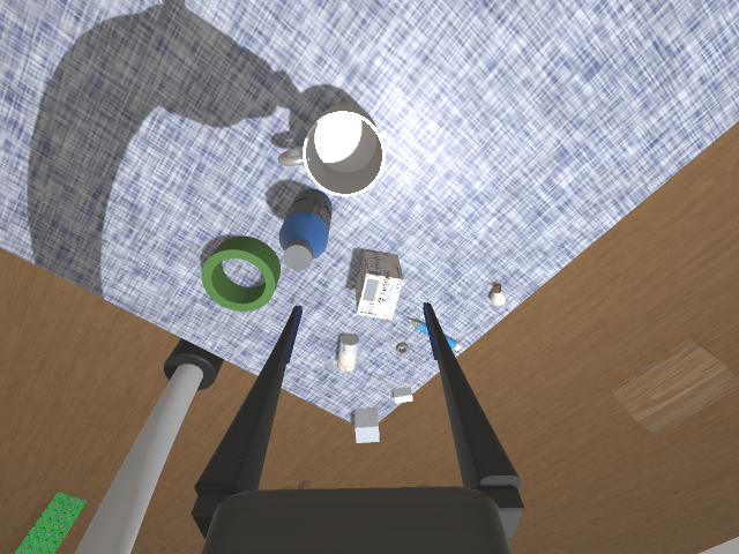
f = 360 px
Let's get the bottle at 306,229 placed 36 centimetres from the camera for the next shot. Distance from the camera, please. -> Approx. 39 centimetres.
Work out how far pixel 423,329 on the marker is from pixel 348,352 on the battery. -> Approx. 13 centimetres.
